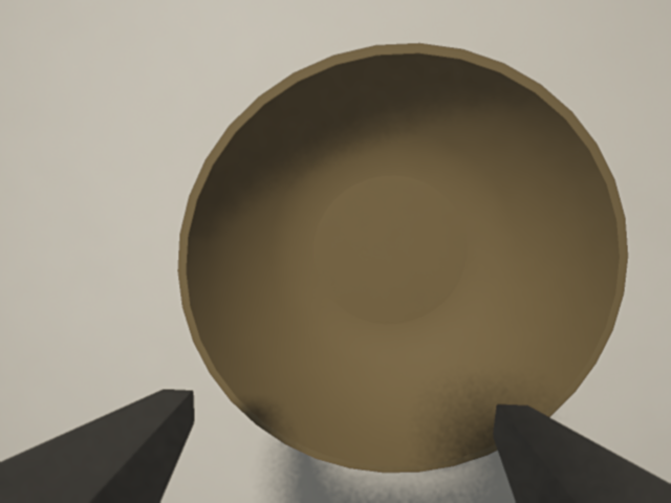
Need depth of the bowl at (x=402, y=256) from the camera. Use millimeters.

212

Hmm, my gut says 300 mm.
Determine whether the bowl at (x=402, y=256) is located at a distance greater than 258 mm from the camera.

No

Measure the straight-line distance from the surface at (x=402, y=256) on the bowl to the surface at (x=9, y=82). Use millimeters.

177

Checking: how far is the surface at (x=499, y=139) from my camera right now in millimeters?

182

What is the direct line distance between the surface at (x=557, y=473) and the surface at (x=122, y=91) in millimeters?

200

